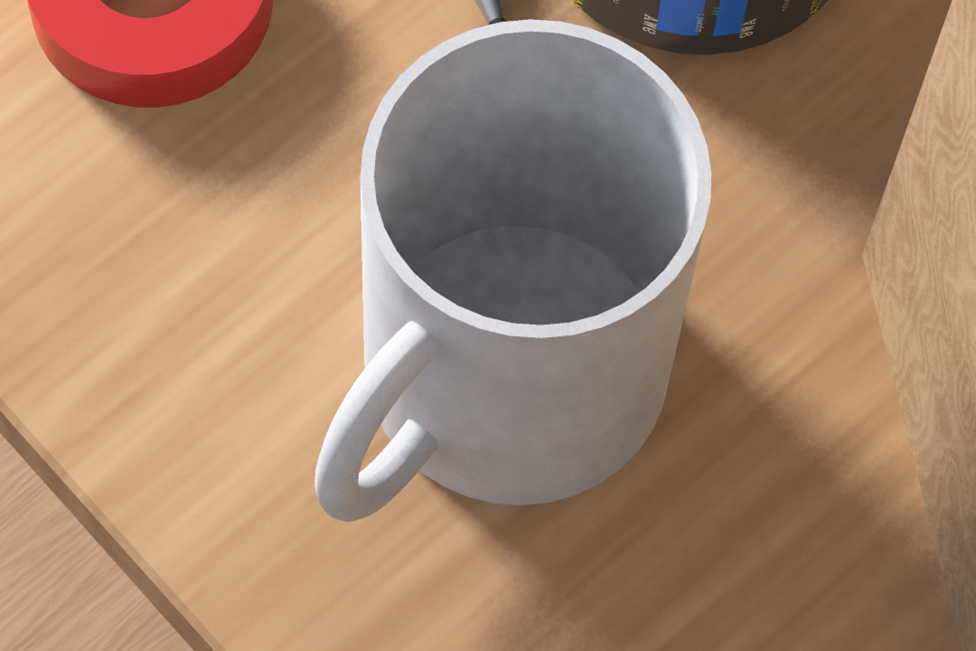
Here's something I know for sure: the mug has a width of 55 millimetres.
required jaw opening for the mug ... 55 millimetres
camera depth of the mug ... 585 millimetres
